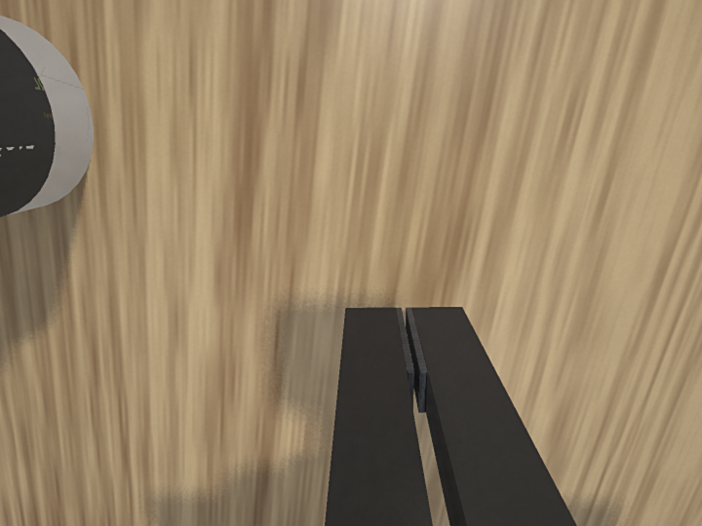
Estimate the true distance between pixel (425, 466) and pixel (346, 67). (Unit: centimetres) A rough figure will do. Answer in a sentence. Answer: The distance is about 12 centimetres.
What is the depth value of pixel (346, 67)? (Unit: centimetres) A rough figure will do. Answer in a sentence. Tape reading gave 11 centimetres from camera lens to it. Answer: That's given as 11 centimetres.
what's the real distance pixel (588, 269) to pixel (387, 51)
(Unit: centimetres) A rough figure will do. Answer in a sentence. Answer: I get 8 centimetres.
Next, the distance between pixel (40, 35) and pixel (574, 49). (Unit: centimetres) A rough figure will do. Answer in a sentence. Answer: I get 13 centimetres.
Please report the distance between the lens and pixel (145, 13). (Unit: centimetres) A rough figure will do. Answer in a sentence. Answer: The camera is 11 centimetres from pixel (145, 13).
